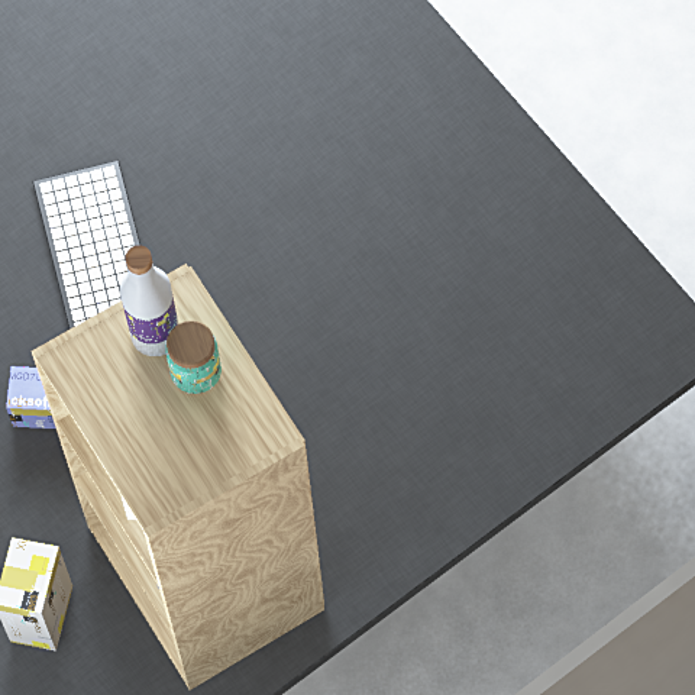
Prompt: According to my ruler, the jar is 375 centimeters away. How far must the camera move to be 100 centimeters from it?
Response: 275 centimeters

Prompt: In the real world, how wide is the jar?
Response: About 6 centimeters

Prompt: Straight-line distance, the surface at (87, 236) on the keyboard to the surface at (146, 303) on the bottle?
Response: About 92 centimeters

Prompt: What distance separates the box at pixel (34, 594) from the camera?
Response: About 424 centimeters

